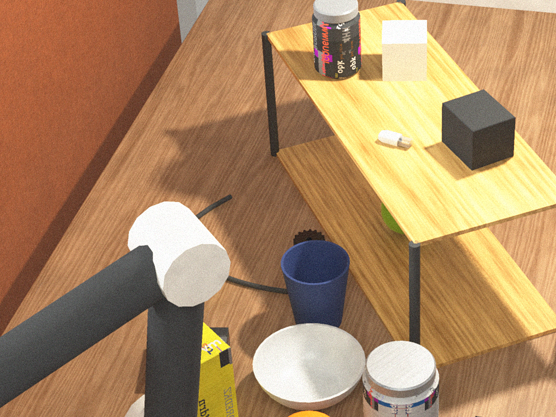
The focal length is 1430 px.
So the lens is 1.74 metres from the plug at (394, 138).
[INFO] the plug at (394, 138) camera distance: 1.74 metres
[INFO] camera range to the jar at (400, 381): 1.55 metres
